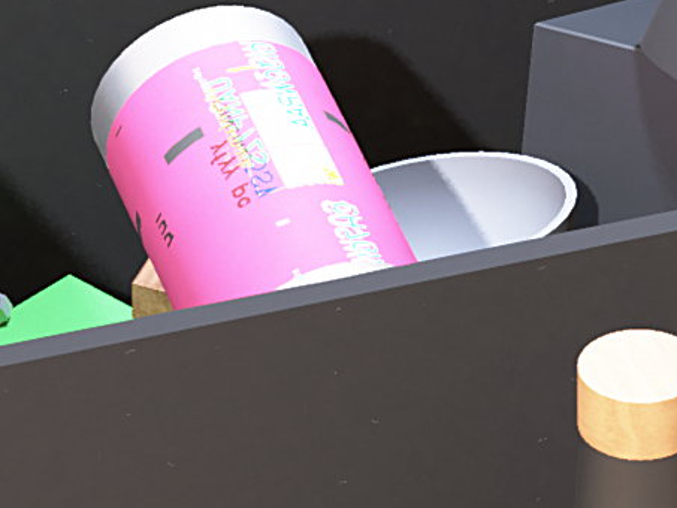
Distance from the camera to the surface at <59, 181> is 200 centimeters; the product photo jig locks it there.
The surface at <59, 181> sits 200 centimeters from the camera.
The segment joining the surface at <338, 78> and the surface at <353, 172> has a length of 25.8 centimeters.
